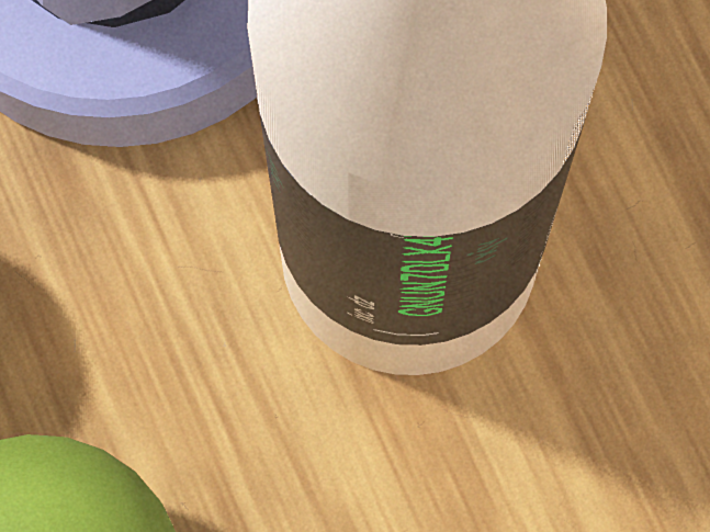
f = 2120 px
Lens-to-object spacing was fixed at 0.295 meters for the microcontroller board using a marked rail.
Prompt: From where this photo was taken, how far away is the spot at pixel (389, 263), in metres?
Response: Around 0.498 meters.

